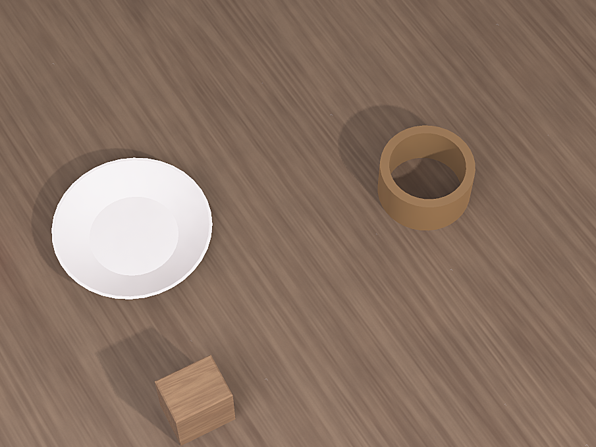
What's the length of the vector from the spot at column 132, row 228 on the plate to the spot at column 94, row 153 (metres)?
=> Taking depth into account, the spot at column 132, row 228 on the plate and the spot at column 94, row 153 are 0.1m apart.
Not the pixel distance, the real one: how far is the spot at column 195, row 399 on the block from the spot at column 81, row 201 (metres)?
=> Between the spot at column 195, row 399 on the block and the spot at column 81, row 201, the distance is 0.27m.
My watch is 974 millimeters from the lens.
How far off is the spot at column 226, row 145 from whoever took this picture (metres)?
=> Along the camera's viewing axis, the spot at column 226, row 145 is 1.48m out.
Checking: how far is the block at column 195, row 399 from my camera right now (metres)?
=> The camera sees the block at column 195, row 399 at a depth of 1.28m.
